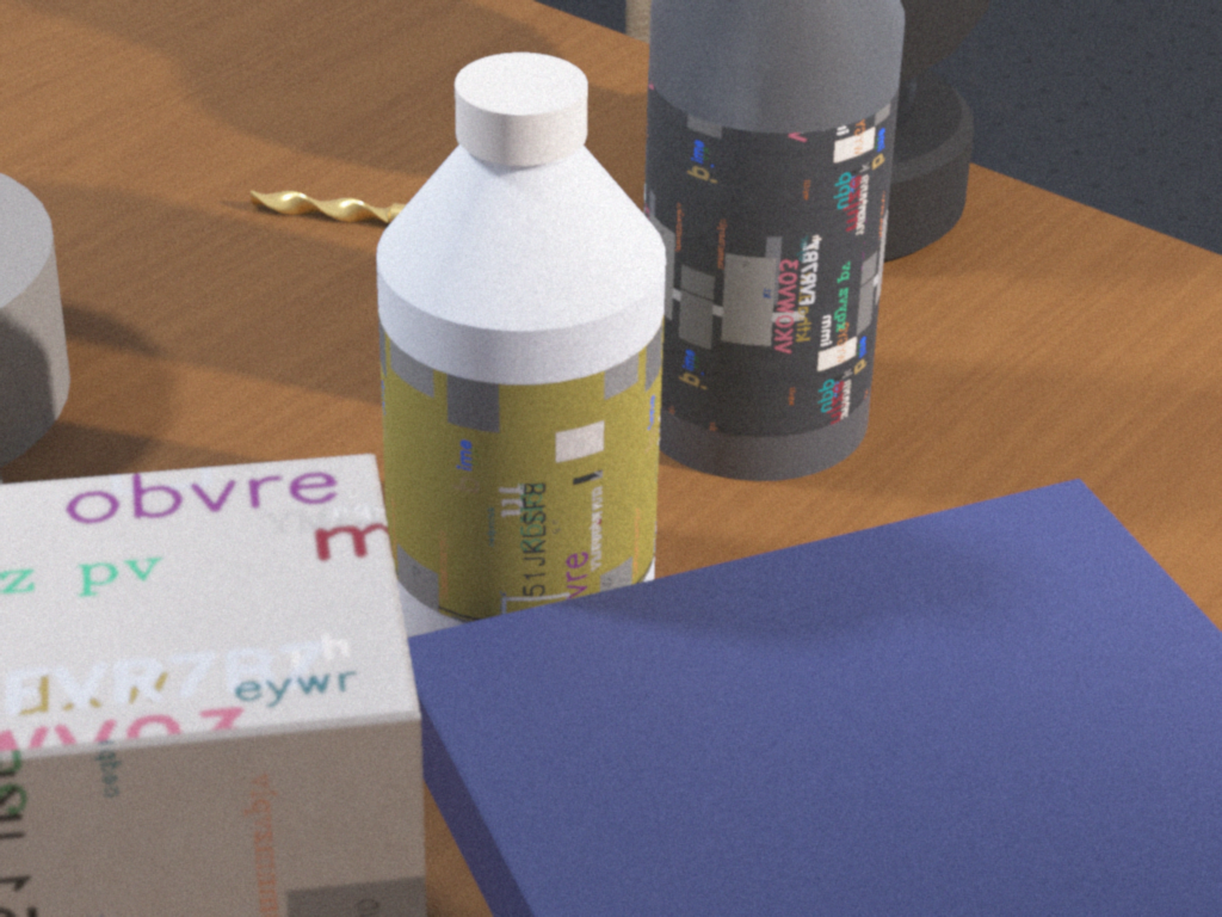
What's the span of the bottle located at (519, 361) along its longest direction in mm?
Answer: 134
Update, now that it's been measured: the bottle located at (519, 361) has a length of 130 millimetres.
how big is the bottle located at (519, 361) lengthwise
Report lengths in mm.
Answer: 130
